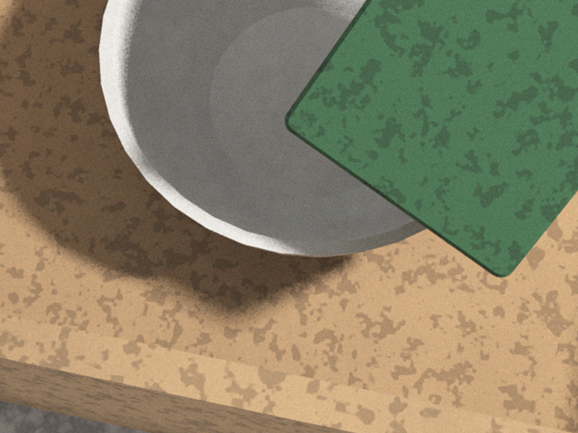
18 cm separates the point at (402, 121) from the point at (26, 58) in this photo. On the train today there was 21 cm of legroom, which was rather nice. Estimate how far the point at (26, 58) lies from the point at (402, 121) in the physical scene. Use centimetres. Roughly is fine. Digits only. 18
